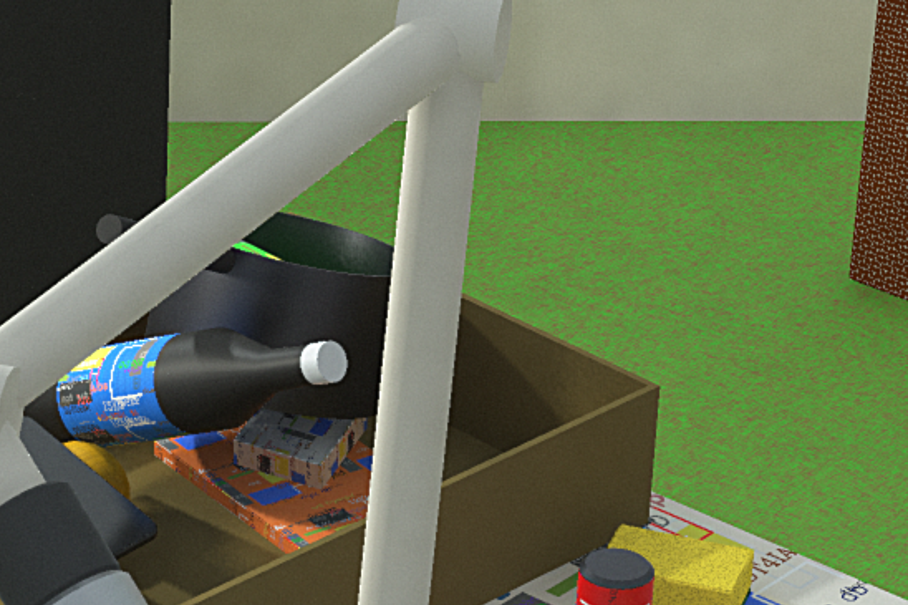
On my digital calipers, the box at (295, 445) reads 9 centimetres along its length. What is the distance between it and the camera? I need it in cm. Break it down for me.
Actual span ≈ 9.0 cm (your figure)
Endpoints: (234, 443), (346, 453)
Span in the image = √((346 − 234)² + (453 − 443)²) = 112 px
Focal length ≈ 4450 px
Distance from the camera = focal length × actual span ÷ span in the image = 4450 × 9.0 ÷ 112 = 357.6 cm
